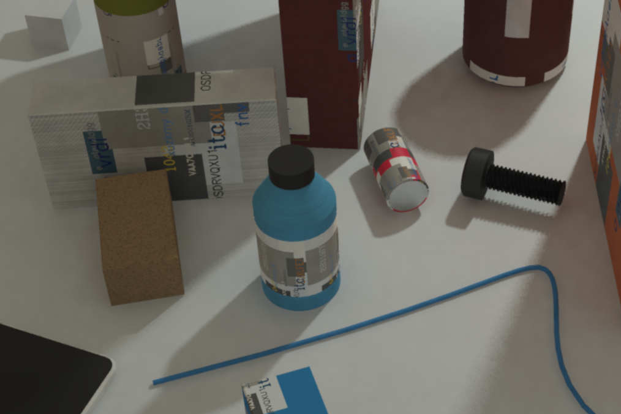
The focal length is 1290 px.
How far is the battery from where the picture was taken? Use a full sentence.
The battery sits 0.953 m from the camera.
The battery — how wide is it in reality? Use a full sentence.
The width across the battery works out to 0.032 m.
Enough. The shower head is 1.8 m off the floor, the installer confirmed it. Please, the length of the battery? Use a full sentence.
The span of the battery along its longest direction is 0.068 m.
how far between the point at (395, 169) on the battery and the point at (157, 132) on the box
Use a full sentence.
The distance from the point at (395, 169) on the battery to the point at (157, 132) on the box is 0.175 m.
